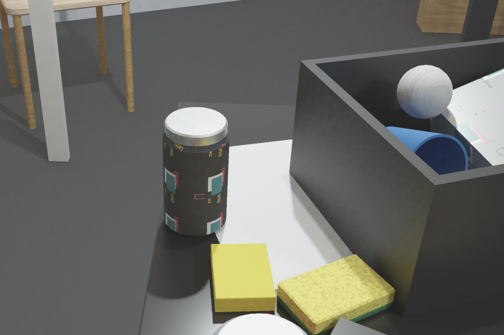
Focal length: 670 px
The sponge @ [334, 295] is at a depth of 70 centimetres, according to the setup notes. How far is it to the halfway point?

35 centimetres

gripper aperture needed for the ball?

Approximately 6.4 centimetres

